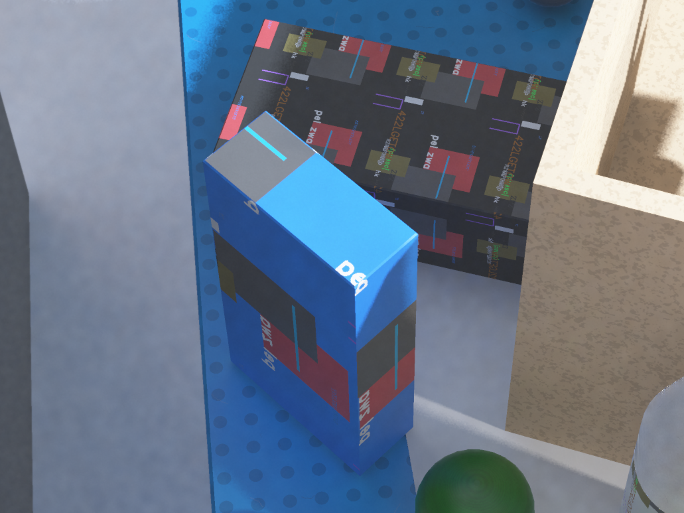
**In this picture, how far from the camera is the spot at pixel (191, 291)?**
1.796 meters.

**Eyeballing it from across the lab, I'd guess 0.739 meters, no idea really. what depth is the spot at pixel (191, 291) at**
1.796 meters.

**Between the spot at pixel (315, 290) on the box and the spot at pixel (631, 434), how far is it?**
0.19 meters.

